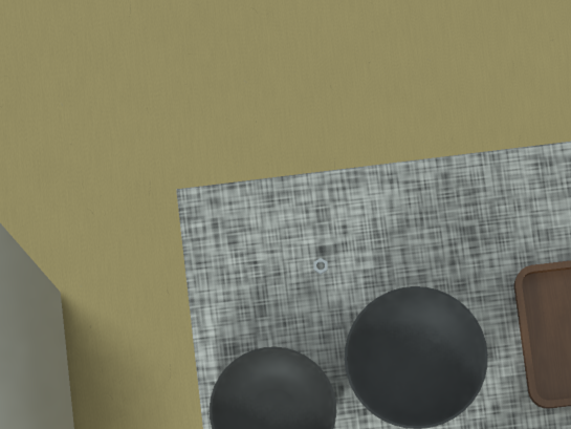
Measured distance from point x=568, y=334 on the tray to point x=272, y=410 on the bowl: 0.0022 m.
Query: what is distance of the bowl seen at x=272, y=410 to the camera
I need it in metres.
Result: roughly 2.29 m
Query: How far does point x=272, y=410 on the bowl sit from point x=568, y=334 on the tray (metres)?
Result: 0.0022 m can't be right. It looks like about 0.36 m.
